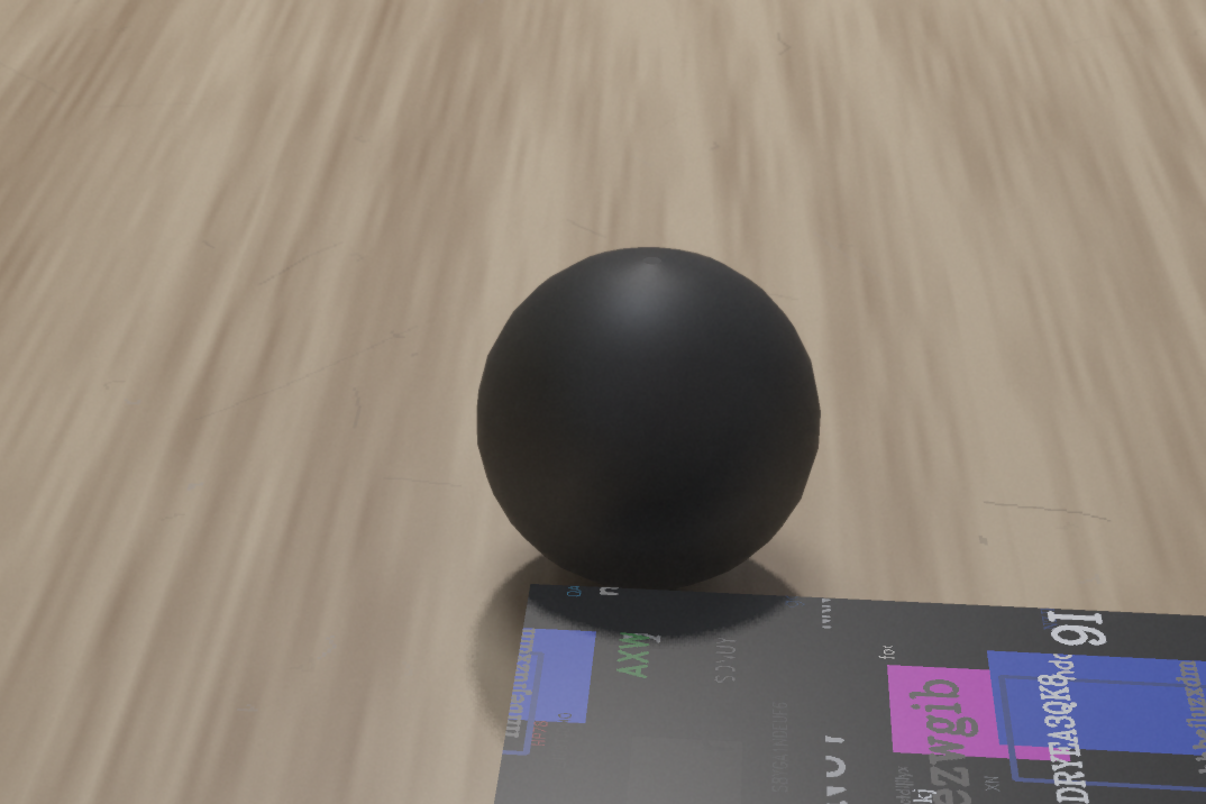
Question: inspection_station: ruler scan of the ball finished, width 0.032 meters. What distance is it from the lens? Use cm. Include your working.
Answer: Physical size = 3.2 cm (as stated)
Edge pixels: (477, 418), (820, 418)
Size in pixels = 820 - 477 = 343 px
Focal length ≈ 2580 px
Distance = focal length × physical size / size in pixels = 2580 × 3.2 / 343 = 24.1 cm
